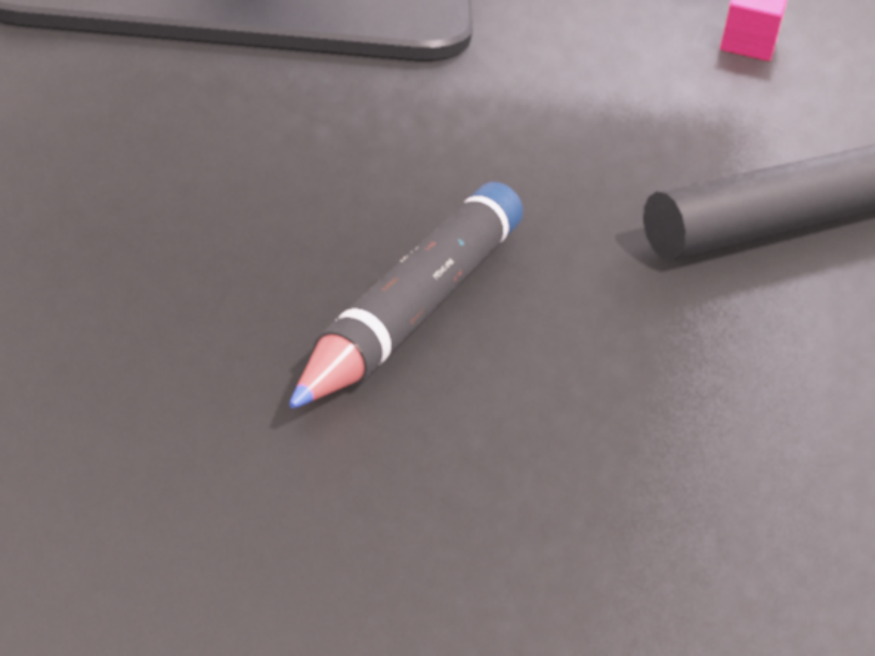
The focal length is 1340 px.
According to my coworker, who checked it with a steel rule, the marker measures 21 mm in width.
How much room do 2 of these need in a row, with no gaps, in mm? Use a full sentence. It works out to 42 mm.
